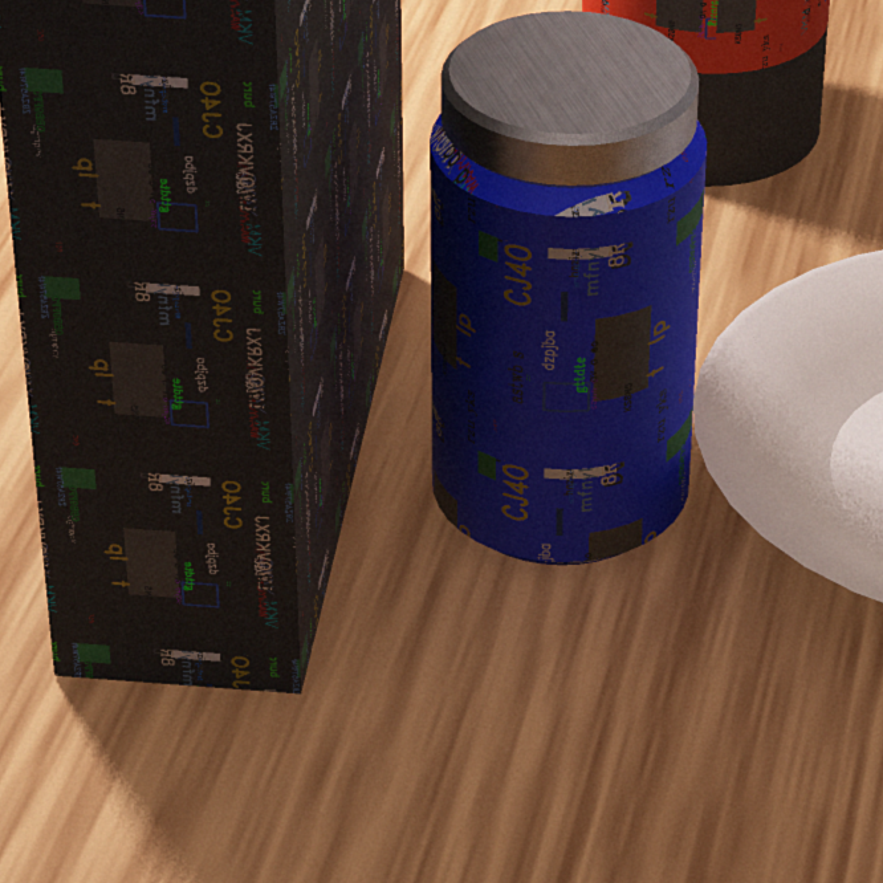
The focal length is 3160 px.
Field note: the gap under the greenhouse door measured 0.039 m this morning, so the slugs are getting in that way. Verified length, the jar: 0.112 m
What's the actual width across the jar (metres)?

0.053 m

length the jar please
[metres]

0.112 m

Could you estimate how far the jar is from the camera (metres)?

0.604 m

